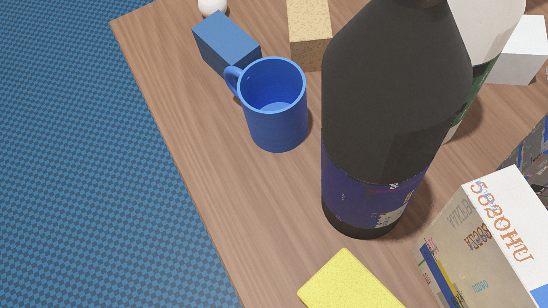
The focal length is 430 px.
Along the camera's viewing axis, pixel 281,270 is 44 cm out.
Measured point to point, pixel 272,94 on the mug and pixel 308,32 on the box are 8.3 cm apart.
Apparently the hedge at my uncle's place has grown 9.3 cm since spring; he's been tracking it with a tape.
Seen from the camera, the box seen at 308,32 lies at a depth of 49.6 cm.
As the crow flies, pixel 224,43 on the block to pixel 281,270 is 26.4 cm.
